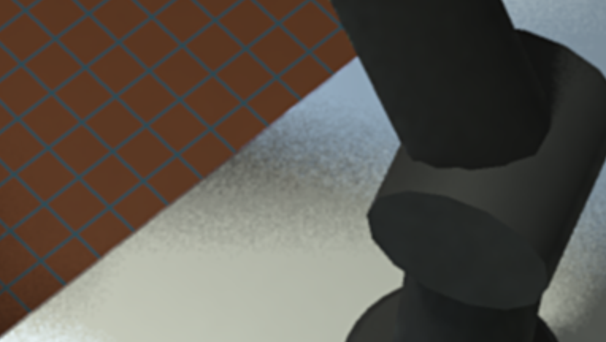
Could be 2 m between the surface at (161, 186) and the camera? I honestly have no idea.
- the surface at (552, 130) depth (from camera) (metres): 1.5
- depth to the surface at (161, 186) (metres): 2.6
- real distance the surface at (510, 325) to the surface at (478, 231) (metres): 0.1
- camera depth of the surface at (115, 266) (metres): 1.7
